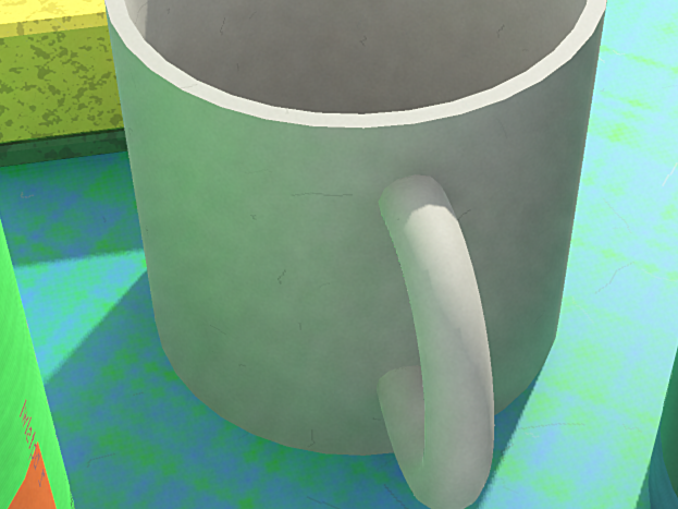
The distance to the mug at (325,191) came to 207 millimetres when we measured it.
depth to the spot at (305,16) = 279 millimetres
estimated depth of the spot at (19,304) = 158 millimetres
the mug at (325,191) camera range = 207 millimetres
